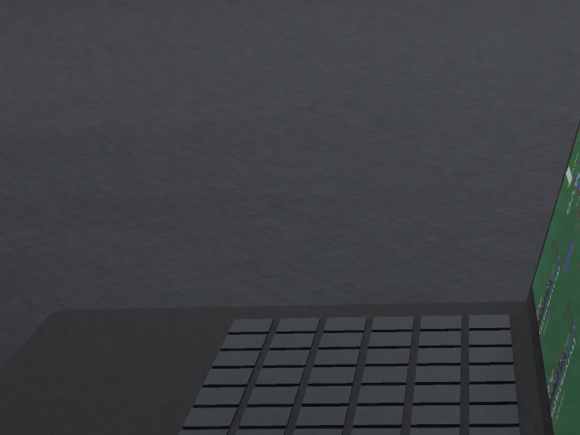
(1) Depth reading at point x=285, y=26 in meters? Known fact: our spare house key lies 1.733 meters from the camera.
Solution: 1.664 meters
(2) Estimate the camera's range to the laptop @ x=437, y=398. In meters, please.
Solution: 0.486 meters
